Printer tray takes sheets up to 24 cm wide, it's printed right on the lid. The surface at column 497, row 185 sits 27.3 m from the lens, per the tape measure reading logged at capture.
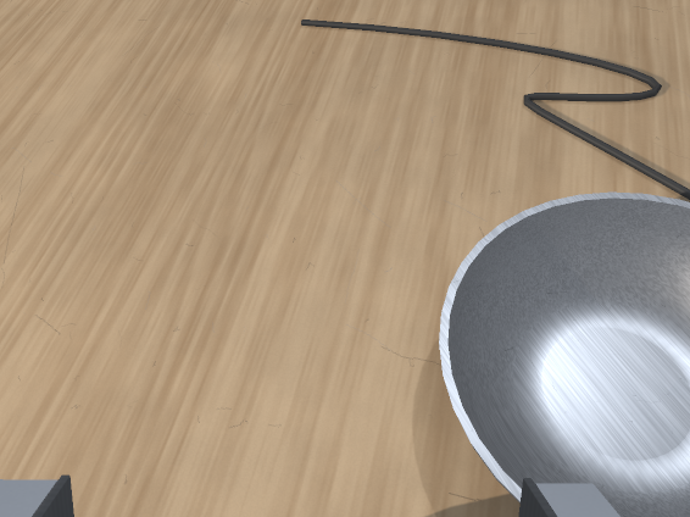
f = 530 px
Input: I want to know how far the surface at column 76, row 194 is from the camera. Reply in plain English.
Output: 30 cm.
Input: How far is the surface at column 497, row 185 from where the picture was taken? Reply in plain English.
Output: It looks closer to 27.3 cm, so I'd double-check that 27.3 m.
